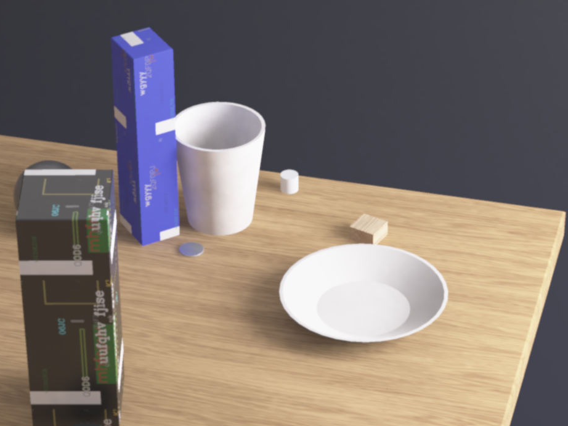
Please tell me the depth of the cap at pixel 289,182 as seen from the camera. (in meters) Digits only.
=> 2.15
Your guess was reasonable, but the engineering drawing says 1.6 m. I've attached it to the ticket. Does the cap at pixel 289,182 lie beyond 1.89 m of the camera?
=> no
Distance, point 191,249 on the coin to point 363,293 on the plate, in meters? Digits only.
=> 0.13
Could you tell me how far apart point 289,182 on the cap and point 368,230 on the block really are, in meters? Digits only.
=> 0.08
